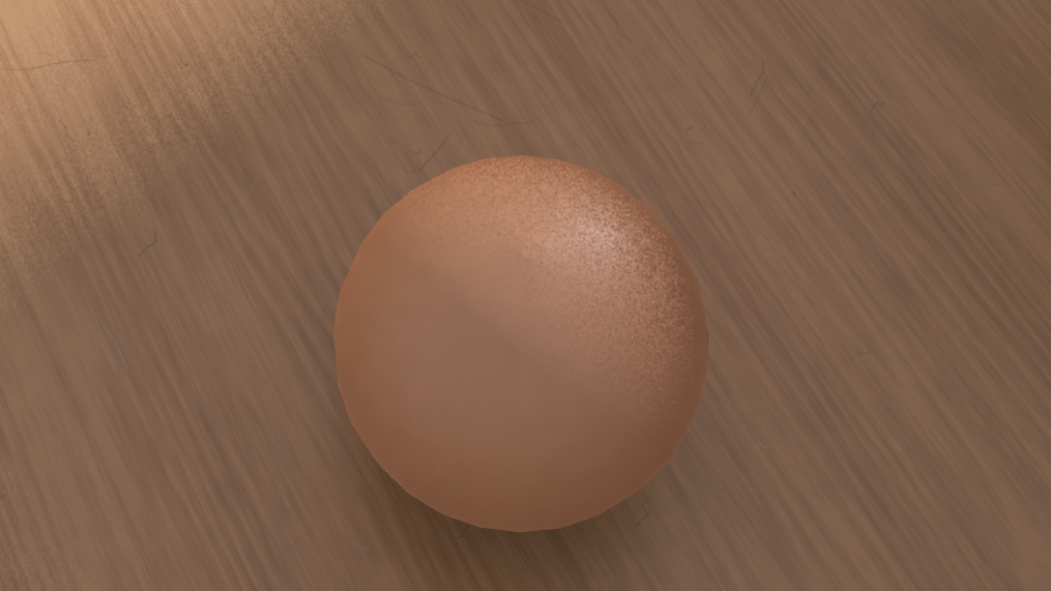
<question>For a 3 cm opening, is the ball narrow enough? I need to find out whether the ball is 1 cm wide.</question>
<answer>no</answer>
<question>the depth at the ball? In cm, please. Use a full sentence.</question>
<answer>The ball is at a depth of 22 cm.</answer>
